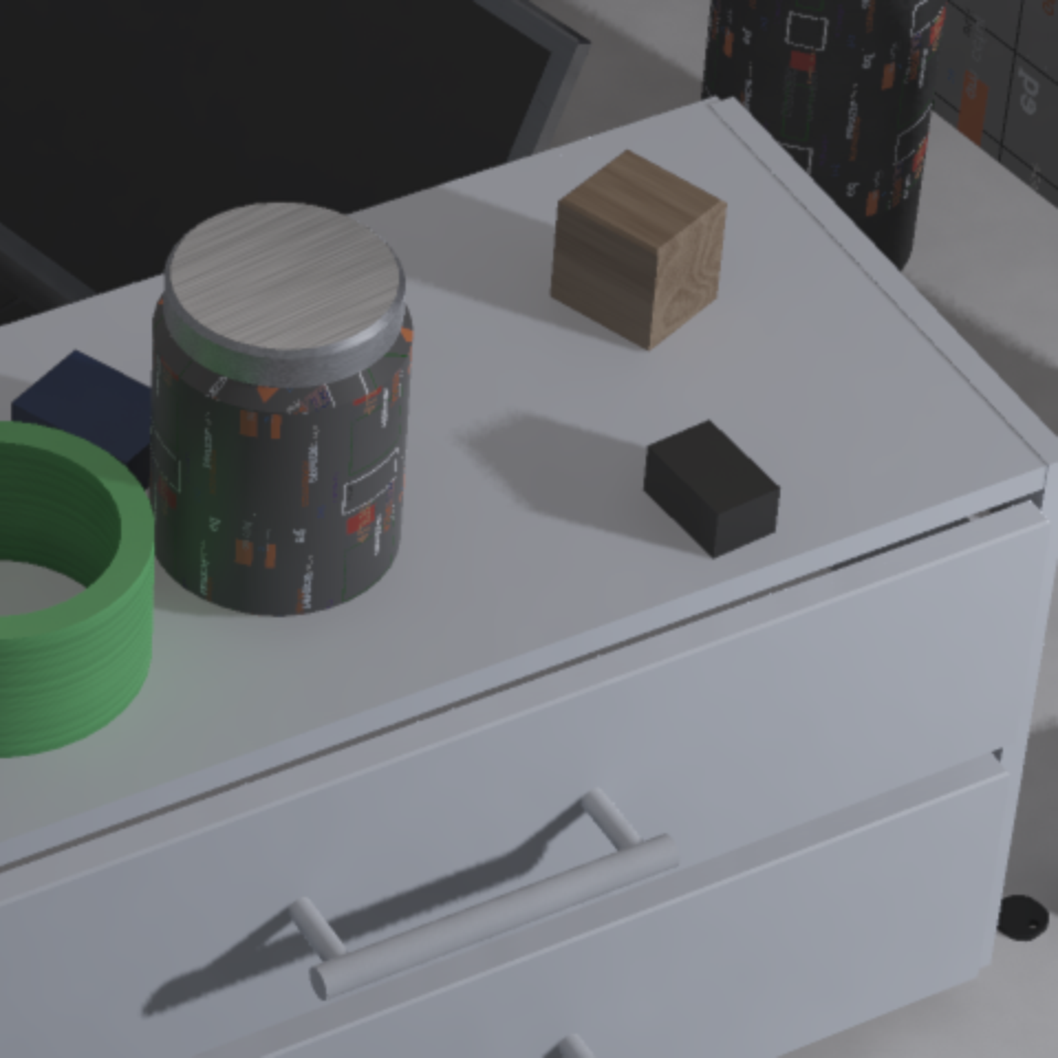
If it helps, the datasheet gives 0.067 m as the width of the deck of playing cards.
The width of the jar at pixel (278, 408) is 0.08 m.
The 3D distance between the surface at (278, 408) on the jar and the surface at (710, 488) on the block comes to 0.16 m.
